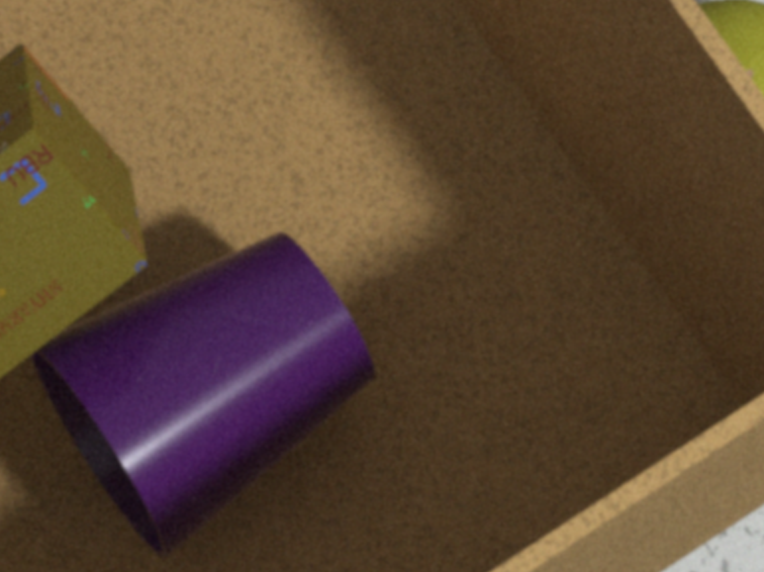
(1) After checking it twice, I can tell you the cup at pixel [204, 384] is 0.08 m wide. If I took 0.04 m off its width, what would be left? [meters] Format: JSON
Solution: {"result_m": 0.04}
